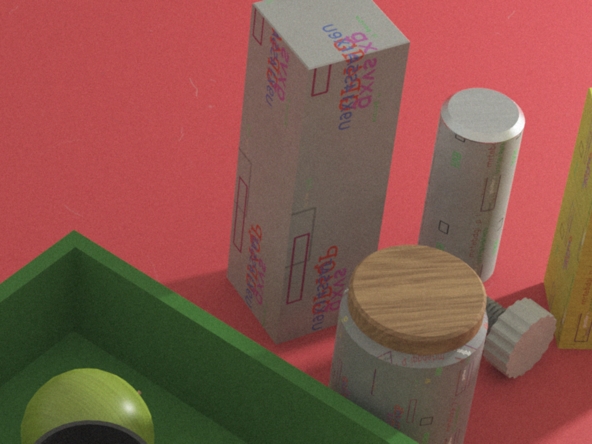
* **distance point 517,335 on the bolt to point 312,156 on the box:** 7.1 inches
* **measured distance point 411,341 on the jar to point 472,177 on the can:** 7.2 inches
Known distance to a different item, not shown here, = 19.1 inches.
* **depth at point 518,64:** 62.3 inches
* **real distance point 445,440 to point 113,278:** 8.7 inches
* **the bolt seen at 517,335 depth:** 51.5 inches
